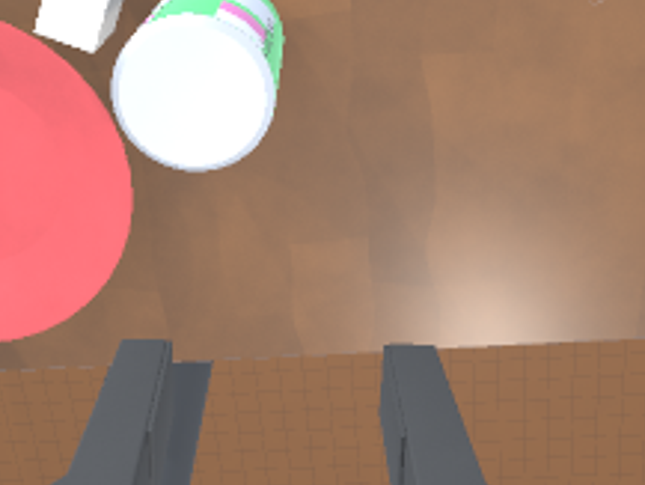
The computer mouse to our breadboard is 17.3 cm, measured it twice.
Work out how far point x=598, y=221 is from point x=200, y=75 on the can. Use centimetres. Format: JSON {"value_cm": 27.4}
